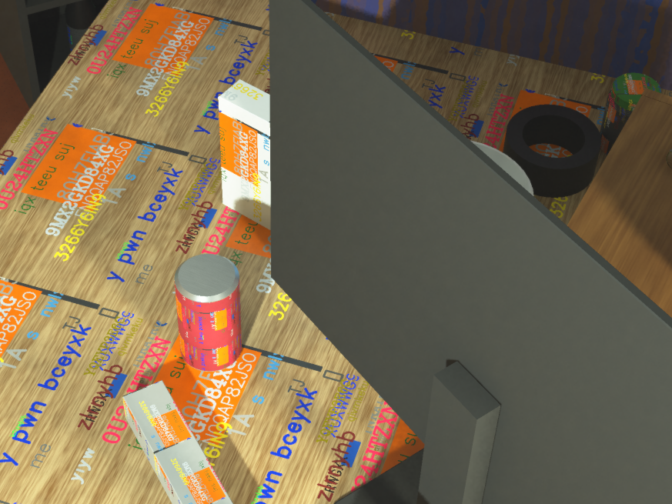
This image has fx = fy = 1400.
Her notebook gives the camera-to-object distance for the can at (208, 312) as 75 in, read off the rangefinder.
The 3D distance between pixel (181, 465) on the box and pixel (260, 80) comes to 33 in.
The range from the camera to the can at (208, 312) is 75 in.
